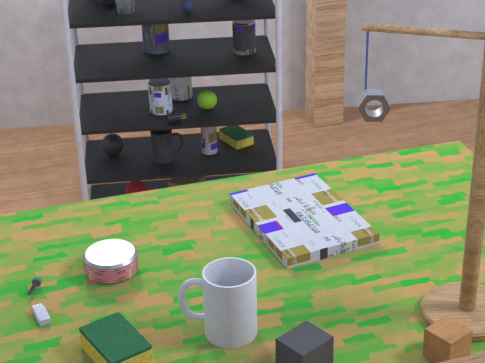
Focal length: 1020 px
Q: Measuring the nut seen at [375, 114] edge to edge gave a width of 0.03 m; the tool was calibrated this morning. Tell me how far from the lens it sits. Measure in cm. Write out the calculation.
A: Real size ≈ 3.0 cm (from the question)
Edges: (357, 105), (390, 105)
Size in the image = 390 − 357 = 33 px
Depth = focal length × real size ÷ size in the image = 1020 × 3.0 ÷ 33 = 92.7 cm
